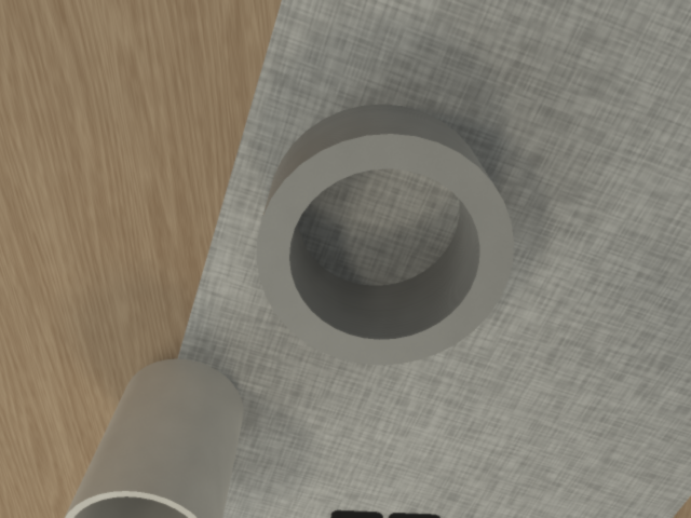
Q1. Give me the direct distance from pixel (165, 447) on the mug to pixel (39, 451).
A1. Around 133 millimetres

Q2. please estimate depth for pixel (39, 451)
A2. Around 365 millimetres

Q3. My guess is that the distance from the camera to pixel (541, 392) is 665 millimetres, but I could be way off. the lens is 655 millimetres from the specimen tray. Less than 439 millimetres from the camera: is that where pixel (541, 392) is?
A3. Yes

